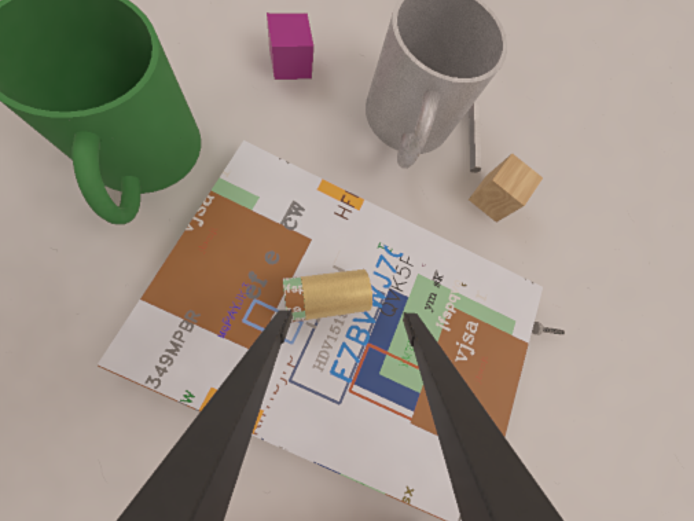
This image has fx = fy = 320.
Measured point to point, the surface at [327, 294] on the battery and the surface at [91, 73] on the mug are 206 mm apart.
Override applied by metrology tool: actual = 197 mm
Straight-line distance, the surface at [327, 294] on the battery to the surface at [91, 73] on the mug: 197 mm.
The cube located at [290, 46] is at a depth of 220 mm.
